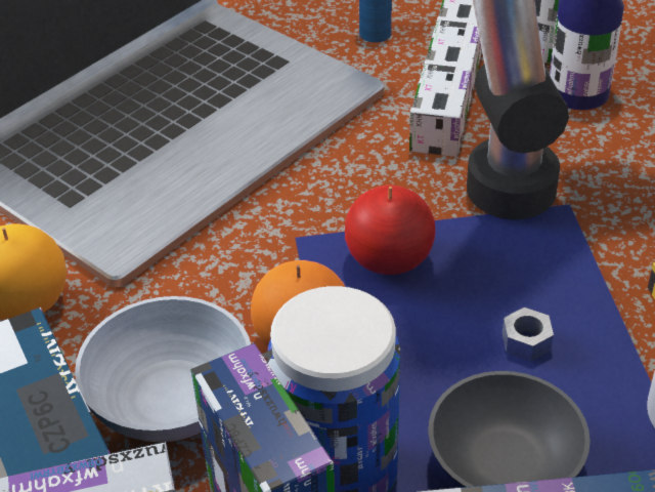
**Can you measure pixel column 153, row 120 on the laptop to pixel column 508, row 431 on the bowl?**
Around 435 millimetres.

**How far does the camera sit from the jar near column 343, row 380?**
Around 646 millimetres.

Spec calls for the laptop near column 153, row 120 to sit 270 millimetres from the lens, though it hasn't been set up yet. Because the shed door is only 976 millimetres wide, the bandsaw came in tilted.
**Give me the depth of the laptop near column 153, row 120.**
Around 1025 millimetres.

